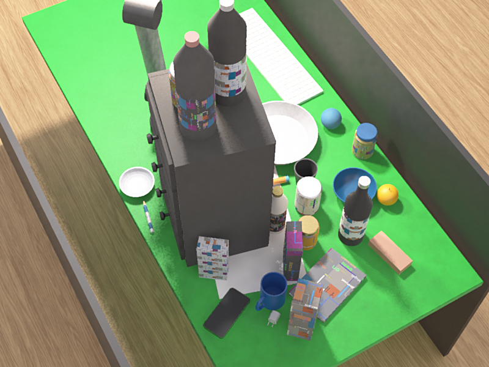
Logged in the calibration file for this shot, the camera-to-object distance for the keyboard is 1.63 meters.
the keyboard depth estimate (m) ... 1.63
